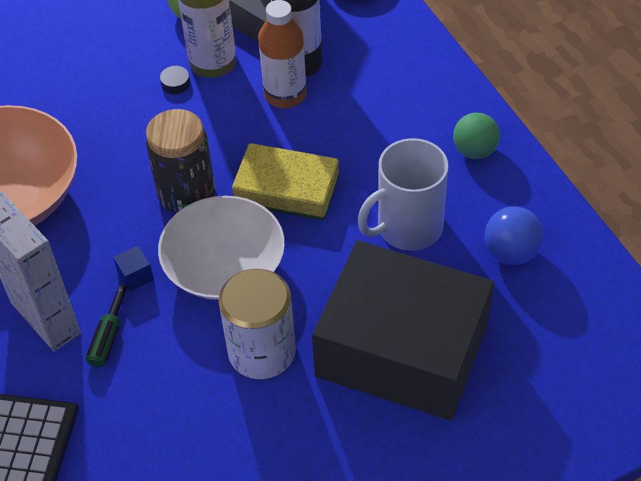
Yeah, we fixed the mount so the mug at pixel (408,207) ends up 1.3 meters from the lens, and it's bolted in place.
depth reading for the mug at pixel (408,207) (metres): 1.3
